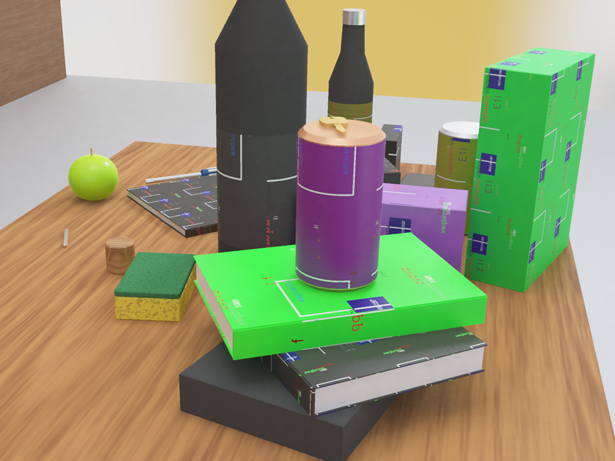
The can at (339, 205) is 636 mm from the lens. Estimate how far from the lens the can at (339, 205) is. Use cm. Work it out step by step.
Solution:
Depth ≈ 63.6 cm (your figure)
Answer: 63.6 cm
